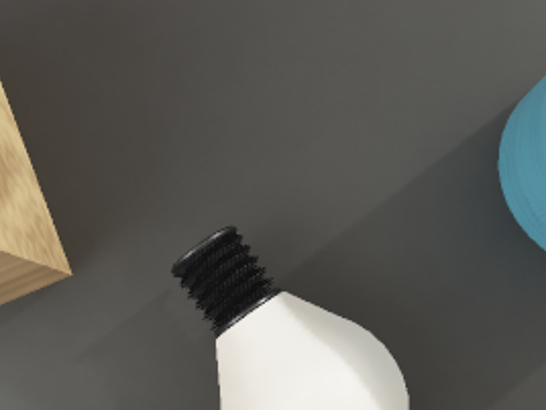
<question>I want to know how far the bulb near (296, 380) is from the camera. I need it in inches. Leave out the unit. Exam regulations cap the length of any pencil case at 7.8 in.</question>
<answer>3.8</answer>
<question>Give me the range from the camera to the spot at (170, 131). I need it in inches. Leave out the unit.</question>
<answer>5</answer>
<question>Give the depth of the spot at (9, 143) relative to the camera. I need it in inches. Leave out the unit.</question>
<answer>4.6</answer>
